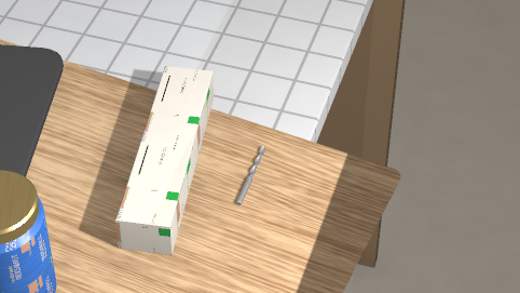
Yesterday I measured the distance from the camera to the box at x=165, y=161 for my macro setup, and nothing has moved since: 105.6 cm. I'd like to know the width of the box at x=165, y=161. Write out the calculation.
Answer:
Distance from the camera = 105.6 cm (given)
Edges: (137, 151), (194, 167)
Apparent size = √((194 - 137)² + (167 - 151)²) = 59 px
Focal length ≈ 1190 px
Real size = distance from the camera · apparent size / focal length = 105.6 · 59 / 1190 = 5.2 cm
